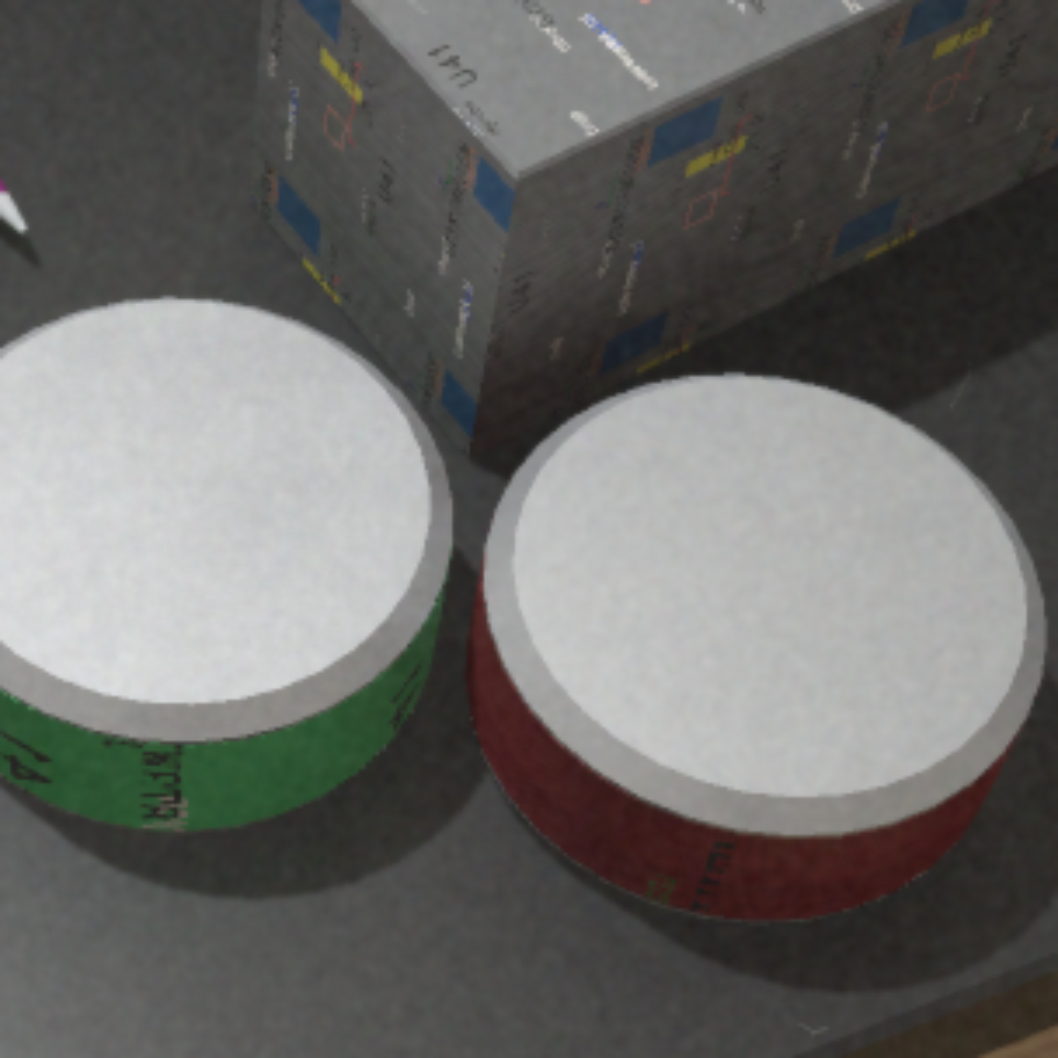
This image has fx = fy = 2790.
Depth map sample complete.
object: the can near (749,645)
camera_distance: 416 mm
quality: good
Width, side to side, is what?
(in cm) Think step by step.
Distance = 41.6 cm (your figure)
Endpoints: (487, 562), (1015, 738)
Apparent span = √((1015 - 487)² + (738 - 562)²) = 557 px
Real span = distance · apparent span / focal length = 41.6 · 557 / 2790 = 8.3 cm
